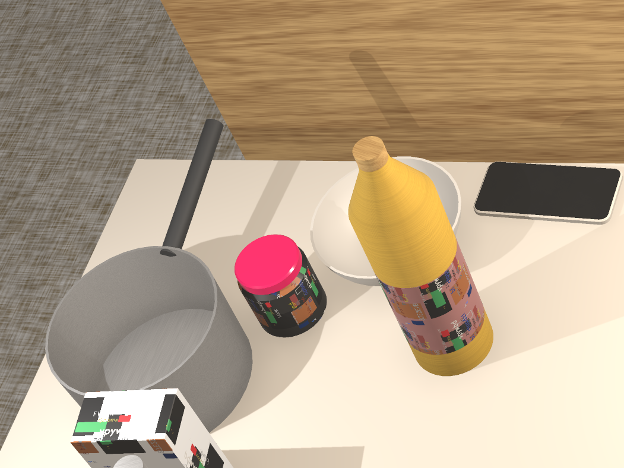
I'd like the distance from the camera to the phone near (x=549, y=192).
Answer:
1.67 m.
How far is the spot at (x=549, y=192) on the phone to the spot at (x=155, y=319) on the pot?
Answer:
0.48 m.
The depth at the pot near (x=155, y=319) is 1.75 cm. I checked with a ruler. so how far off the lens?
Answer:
1.75 cm can't be right. It looks like about 1.75 m.
